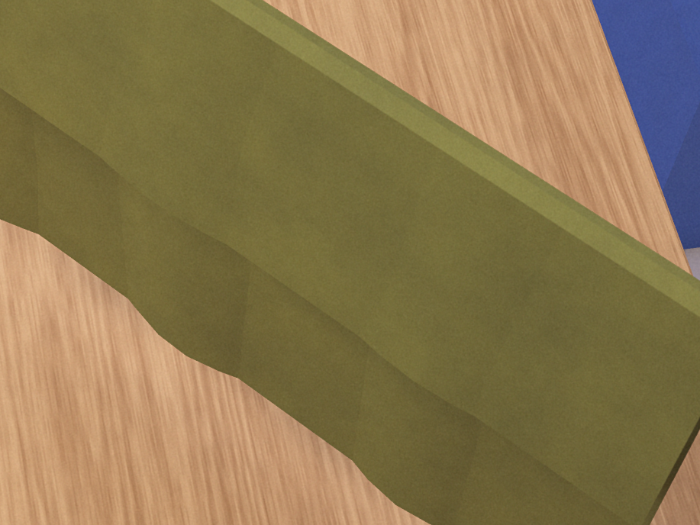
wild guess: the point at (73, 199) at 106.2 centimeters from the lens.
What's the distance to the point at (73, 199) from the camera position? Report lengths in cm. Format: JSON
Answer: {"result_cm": 80.5}
